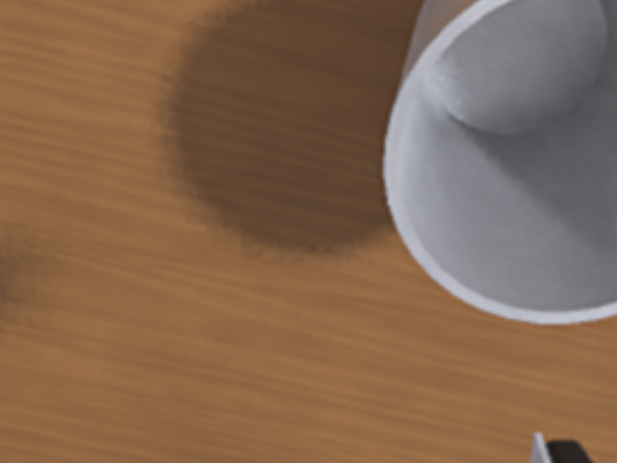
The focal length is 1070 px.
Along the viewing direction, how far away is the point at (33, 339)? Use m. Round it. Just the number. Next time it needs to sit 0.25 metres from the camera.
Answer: 0.36
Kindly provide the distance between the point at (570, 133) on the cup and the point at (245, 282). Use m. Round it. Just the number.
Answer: 0.11
